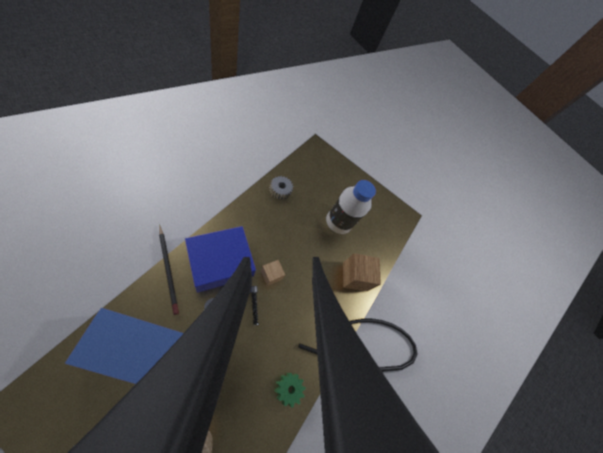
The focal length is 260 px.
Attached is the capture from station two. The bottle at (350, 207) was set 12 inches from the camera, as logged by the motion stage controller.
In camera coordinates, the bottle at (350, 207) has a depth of 12 inches.
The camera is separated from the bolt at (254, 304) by 11 inches.
